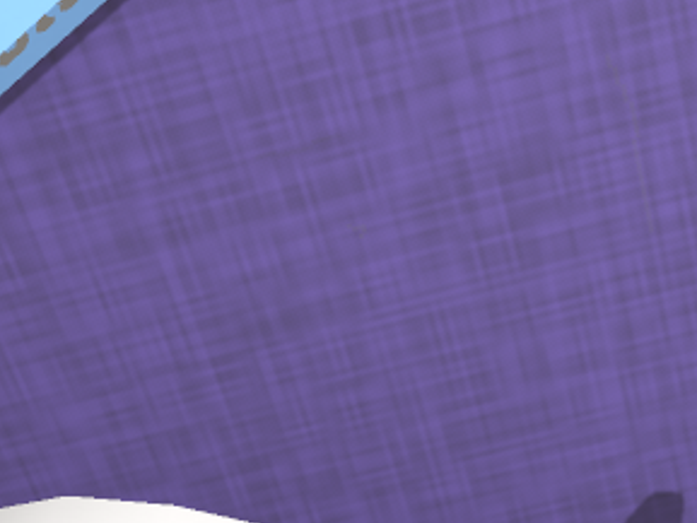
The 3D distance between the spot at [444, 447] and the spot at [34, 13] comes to 71 millimetres.
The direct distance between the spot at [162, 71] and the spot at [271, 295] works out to 30 millimetres.
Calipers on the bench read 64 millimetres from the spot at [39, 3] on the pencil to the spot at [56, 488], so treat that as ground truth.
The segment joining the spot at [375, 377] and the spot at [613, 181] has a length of 39 millimetres.
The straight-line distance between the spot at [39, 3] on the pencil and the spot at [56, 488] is 64 millimetres.
